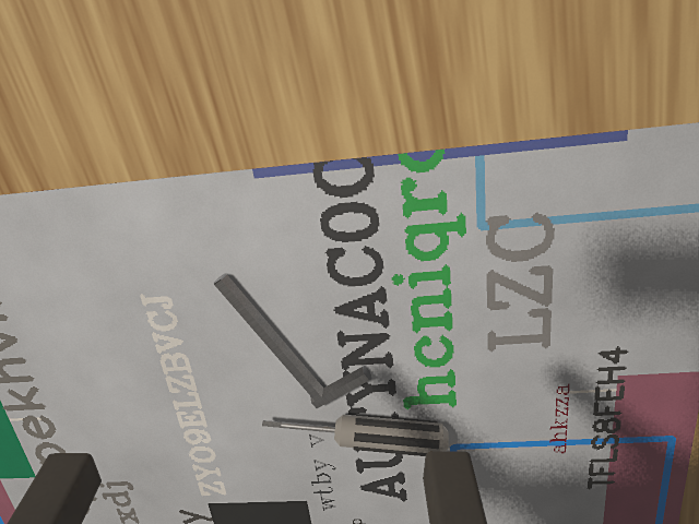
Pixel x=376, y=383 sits 260 millimeters from the camera.
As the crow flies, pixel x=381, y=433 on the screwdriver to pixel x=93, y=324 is 155 millimeters.
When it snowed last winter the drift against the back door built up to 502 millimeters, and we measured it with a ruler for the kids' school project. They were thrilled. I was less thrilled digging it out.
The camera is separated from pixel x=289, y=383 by 264 millimeters.
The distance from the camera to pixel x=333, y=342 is 252 millimeters.
